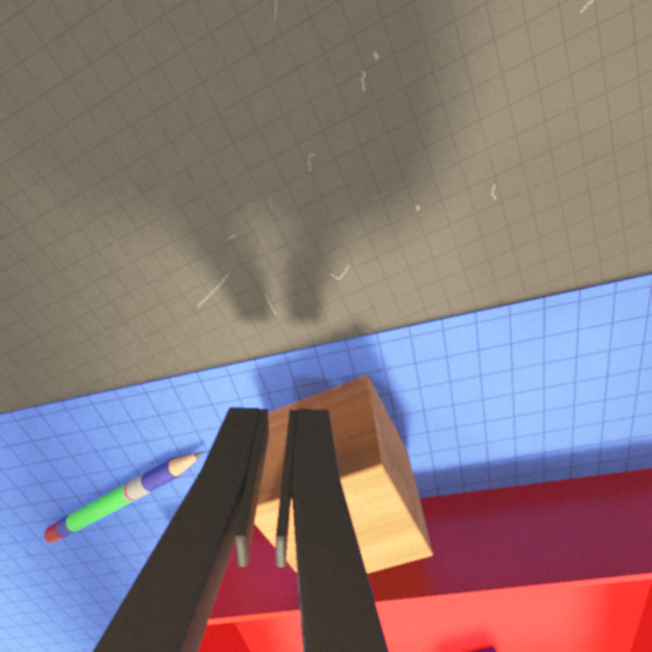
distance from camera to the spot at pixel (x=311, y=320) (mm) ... 142
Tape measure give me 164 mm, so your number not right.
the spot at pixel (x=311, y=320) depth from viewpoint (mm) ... 164
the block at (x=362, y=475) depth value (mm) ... 129
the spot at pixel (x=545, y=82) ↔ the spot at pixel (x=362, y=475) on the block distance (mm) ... 141
